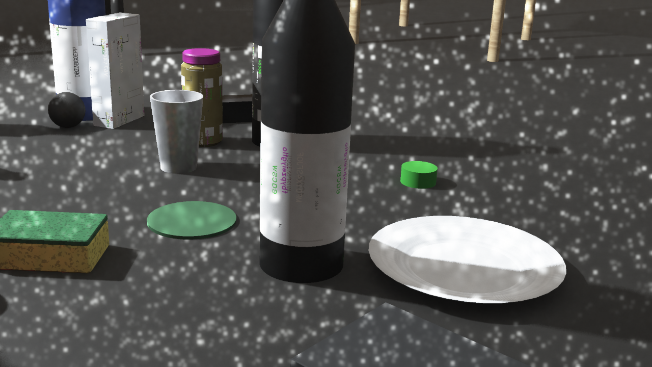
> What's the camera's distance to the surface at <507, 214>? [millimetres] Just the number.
936
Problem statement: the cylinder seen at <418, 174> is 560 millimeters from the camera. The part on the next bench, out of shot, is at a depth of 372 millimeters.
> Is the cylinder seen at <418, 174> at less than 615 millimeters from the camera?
yes
